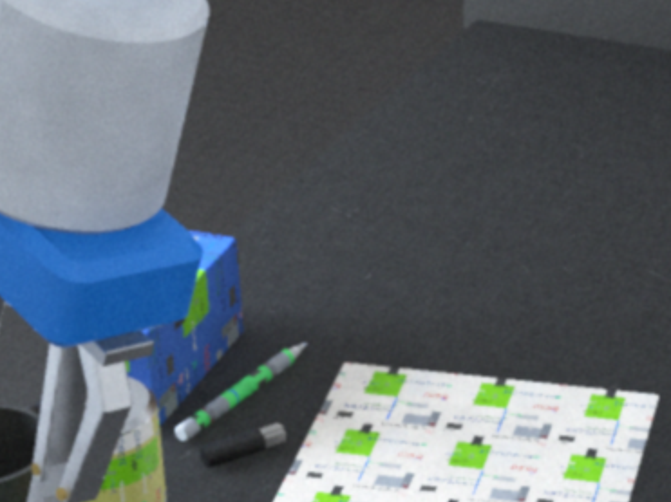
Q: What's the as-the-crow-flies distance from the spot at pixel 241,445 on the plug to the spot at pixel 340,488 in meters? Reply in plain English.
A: roughly 0.07 m
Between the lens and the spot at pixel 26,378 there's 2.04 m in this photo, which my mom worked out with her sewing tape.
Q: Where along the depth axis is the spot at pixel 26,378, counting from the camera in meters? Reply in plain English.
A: Using the given value, 2.04 m.
